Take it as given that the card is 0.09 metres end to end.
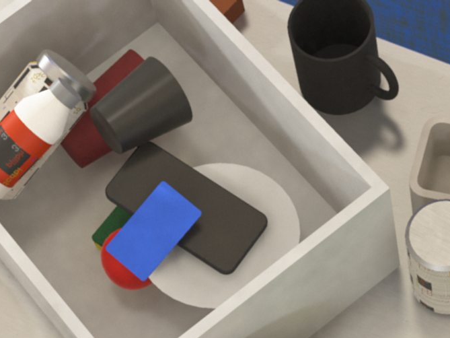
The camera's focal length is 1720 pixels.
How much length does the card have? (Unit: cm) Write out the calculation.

Real span: about 9.0 cm (your figure)
Answer: 9.0 cm
